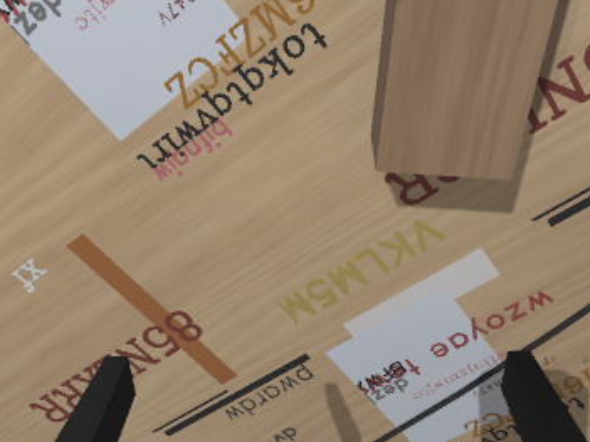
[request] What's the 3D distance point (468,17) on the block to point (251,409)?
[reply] Around 0.24 m
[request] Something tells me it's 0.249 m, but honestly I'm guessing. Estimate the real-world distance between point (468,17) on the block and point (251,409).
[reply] Around 0.24 m
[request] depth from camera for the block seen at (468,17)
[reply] Around 0.188 m
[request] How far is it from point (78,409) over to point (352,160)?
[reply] Around 0.169 m
